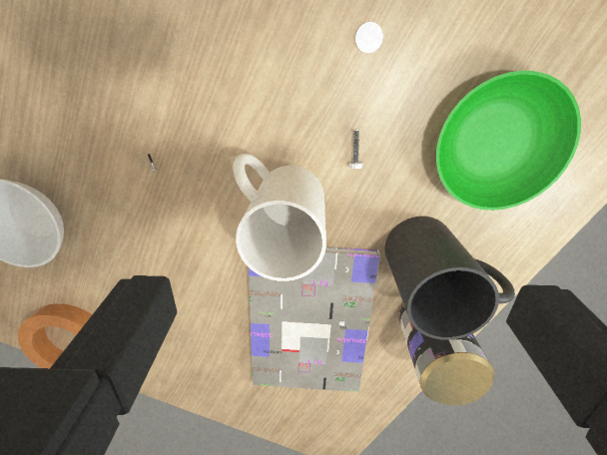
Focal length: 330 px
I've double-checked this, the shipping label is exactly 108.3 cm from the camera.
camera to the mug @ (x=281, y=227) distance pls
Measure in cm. 37.8 cm.
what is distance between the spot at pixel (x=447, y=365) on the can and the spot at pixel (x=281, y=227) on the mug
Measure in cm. 22.3 cm.
